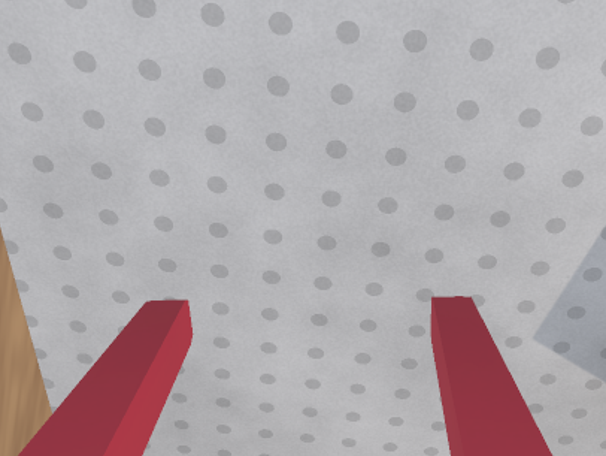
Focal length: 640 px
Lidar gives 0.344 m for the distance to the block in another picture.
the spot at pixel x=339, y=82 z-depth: 0.141 m
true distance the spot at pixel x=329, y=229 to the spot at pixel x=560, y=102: 0.065 m
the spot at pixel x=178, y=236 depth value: 0.174 m
